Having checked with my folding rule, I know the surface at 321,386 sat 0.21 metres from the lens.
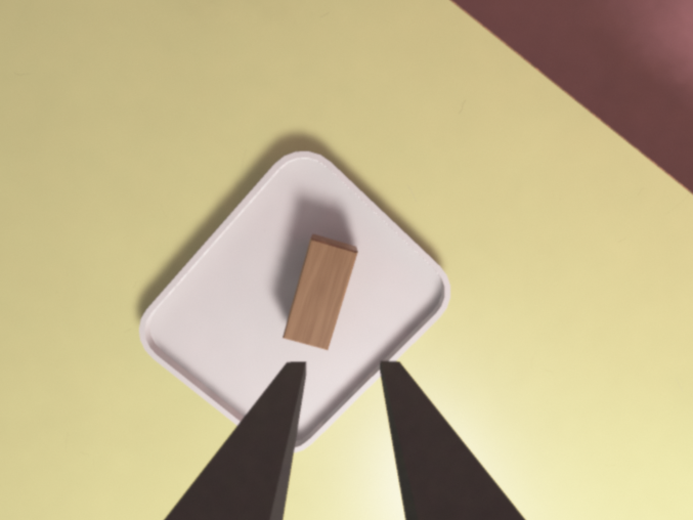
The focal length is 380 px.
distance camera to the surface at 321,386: 0.21 metres
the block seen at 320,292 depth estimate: 0.181 metres
